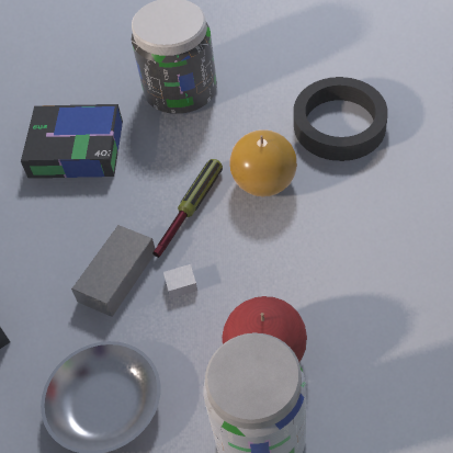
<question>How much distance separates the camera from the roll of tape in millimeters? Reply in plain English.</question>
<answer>Relative to the camera, the roll of tape sits at a depth of 824 mm.</answer>
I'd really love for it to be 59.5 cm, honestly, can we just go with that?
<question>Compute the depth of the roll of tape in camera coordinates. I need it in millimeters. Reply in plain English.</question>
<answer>Seen from the camera, the roll of tape lies at a depth of 824 mm.</answer>
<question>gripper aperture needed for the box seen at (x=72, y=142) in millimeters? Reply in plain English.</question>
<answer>The true width of the box seen at (x=72, y=142) is 94 mm.</answer>
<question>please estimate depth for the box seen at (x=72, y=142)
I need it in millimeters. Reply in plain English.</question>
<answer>The range from the camera to the box seen at (x=72, y=142) is 819 mm.</answer>
